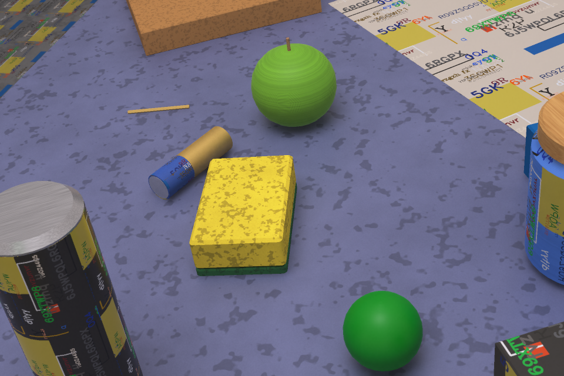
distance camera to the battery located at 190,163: 24 inches.
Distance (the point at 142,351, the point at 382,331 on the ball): 6 inches.
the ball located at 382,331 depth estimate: 17 inches.
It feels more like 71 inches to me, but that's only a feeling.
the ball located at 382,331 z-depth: 17 inches.
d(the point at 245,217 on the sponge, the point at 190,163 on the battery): 4 inches.
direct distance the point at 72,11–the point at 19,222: 101 inches.
